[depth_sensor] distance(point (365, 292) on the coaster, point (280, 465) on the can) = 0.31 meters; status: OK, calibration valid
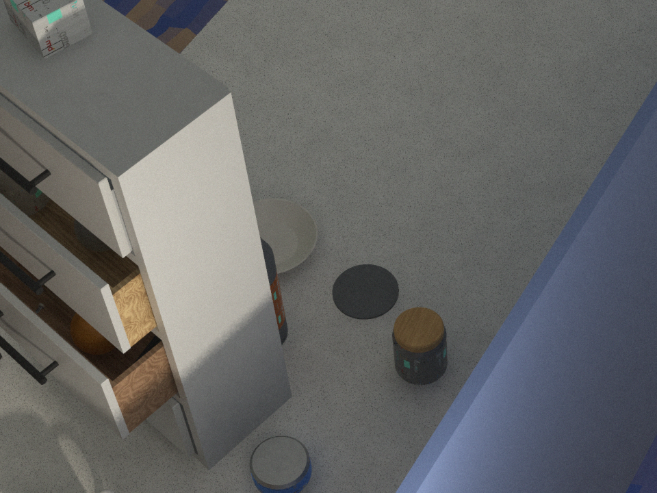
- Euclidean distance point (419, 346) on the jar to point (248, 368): 0.23 meters
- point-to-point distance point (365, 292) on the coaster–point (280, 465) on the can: 0.31 meters
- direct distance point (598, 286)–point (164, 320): 0.58 meters
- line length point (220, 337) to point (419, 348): 0.28 meters
